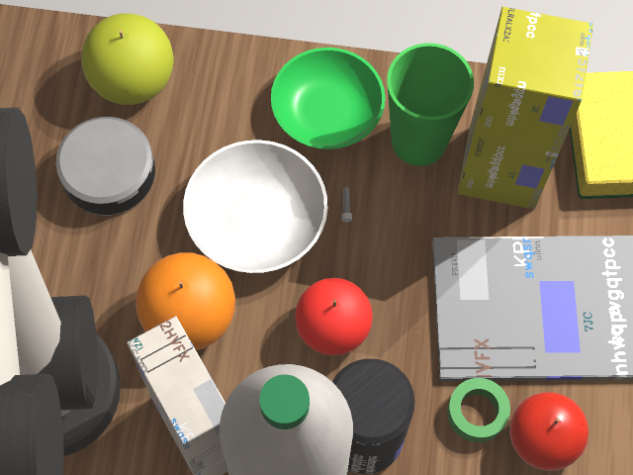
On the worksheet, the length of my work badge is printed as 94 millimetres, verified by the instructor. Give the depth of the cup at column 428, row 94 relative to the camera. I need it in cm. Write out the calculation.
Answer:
True size ≈ 6.9 cm
Edges: (388, 86), (459, 120)
Apparent size = √((459 − 388)² + (120 − 86)²) = 79 px
Focal length ≈ 1270 px
Depth = focal length × true size ÷ apparent size = 1270 × 6.9 ÷ 79 = 110.9 cm
